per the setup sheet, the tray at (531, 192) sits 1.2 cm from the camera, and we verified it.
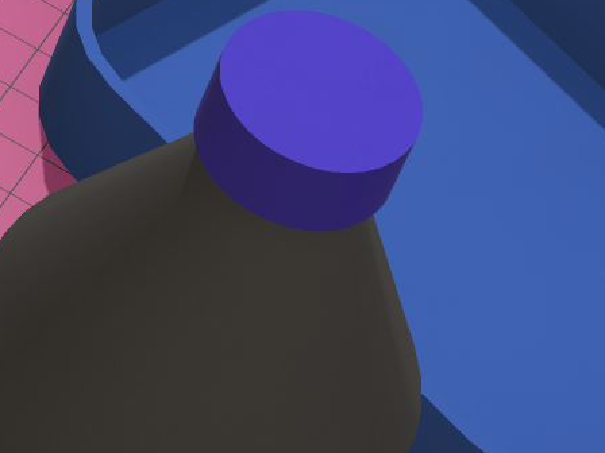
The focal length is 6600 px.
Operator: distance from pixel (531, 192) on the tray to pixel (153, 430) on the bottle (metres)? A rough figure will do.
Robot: ~0.27m.
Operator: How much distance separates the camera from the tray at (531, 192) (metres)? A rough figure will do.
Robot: About 1.2m, going by the photo. Is 1.2 cm a typo?
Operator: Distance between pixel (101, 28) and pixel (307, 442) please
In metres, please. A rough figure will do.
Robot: ~0.25m.
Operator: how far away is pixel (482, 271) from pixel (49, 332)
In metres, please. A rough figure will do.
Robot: ~0.24m.
